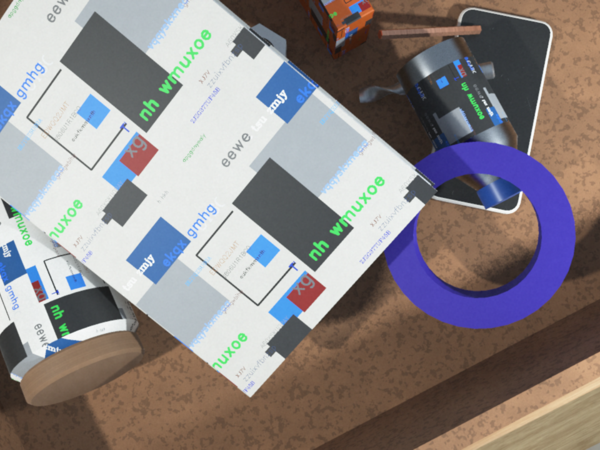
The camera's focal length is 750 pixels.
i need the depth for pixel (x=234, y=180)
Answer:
about 0.431 m
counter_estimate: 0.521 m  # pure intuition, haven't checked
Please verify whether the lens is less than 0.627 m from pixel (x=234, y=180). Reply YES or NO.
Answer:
YES
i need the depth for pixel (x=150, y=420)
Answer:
about 0.547 m
